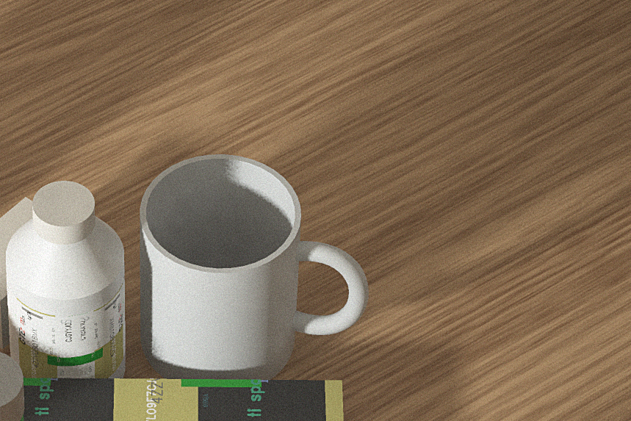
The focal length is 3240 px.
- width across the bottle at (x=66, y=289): 0.06 m
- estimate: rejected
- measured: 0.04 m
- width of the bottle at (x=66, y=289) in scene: 0.04 m
